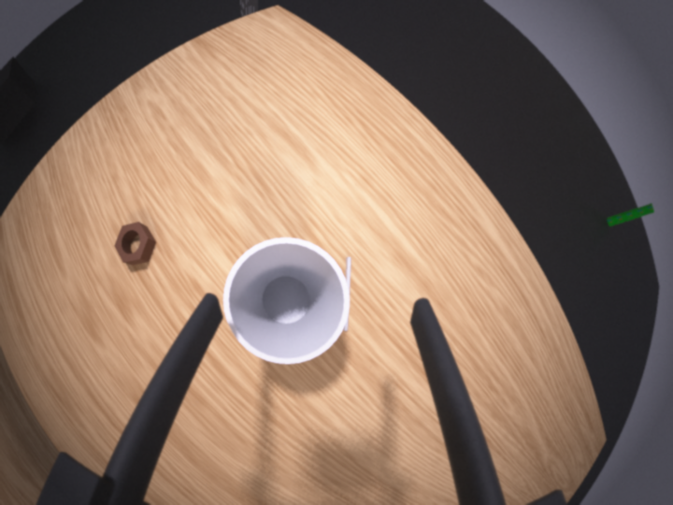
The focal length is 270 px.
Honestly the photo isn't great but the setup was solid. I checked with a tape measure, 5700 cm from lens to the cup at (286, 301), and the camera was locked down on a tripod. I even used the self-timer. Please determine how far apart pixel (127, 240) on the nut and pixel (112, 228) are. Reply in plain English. Around 3.7 cm.
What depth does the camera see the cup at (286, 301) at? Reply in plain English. Roughly 24.6 cm. The 5700 cm figure must have the wrong number or unit.
